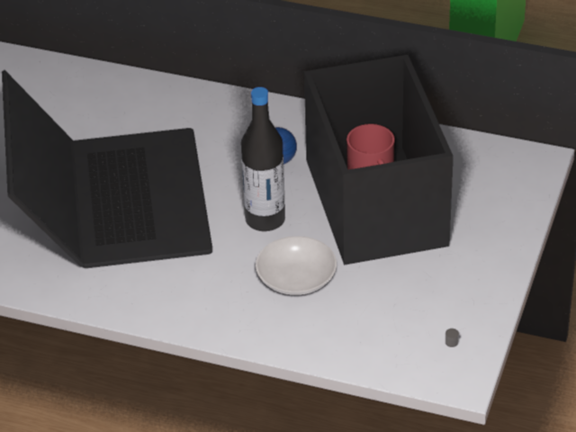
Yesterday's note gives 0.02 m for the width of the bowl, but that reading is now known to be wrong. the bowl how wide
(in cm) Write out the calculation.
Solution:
Distance ~ 350.3 cm
Opposite edges: (256, 265), (336, 265)
Size in the image = 336 - 256 = 80 px
Focal length ~ 1940 px
True size = distance * size in the image / focal length = 350.3 * 80 / 1940 = 14.4 cm
